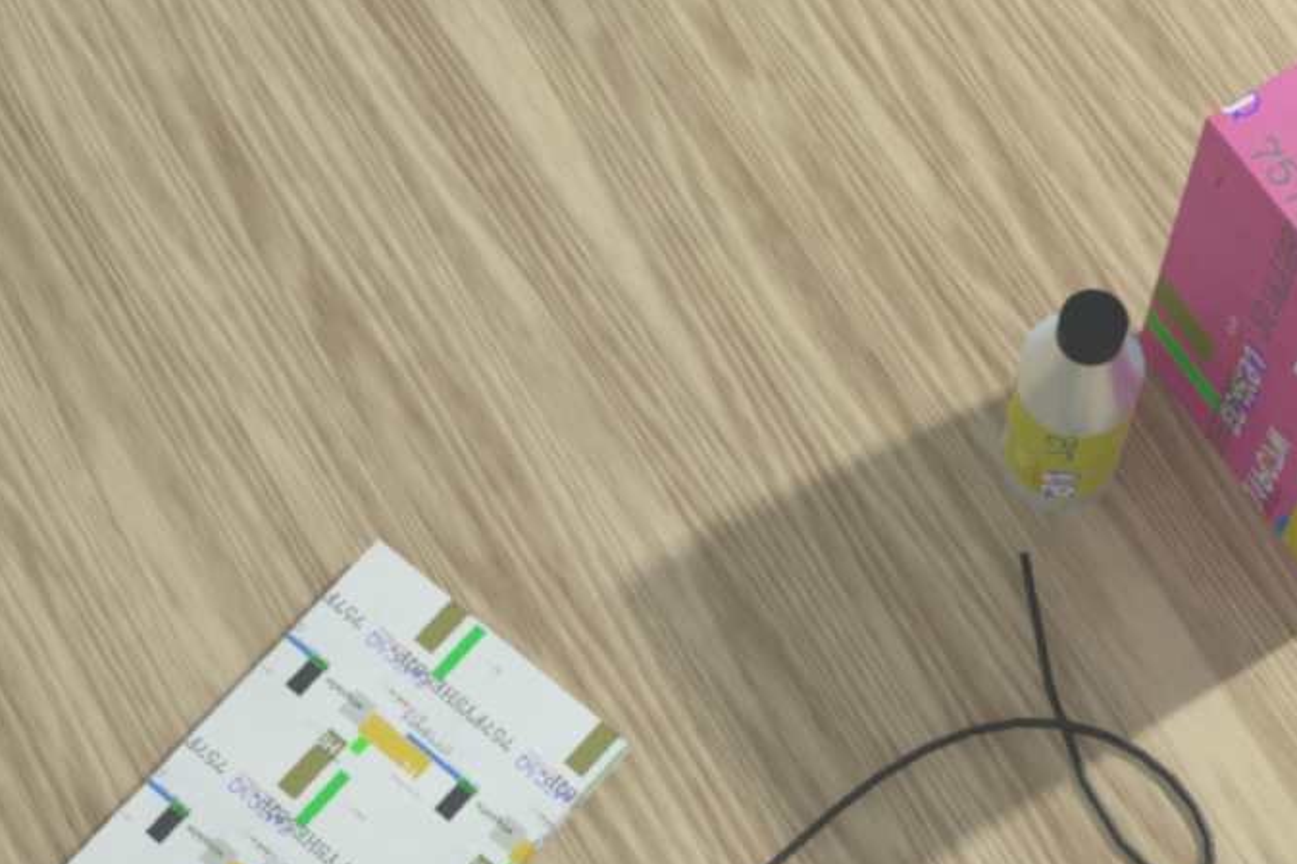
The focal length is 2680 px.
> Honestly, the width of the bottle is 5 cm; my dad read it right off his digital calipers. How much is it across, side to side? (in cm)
5
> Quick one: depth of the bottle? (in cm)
110
